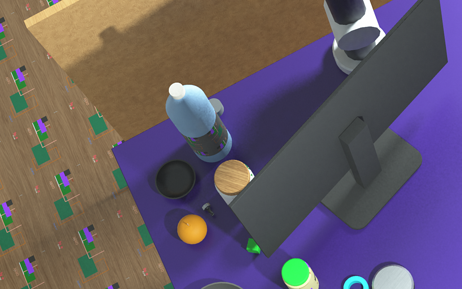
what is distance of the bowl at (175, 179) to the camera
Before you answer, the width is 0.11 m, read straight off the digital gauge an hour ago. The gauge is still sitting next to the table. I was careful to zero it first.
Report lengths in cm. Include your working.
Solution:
Physical size ≈ 11.0 cm (as stated)
Edge pixels: (155, 178), (195, 178)
Size in the image = 195 − 155 = 40 px
Focal length ≈ 1180 px
Depth = focal length × physical size ÷ size in the image = 1180 × 11.0 ÷ 40 = 324.5 cm
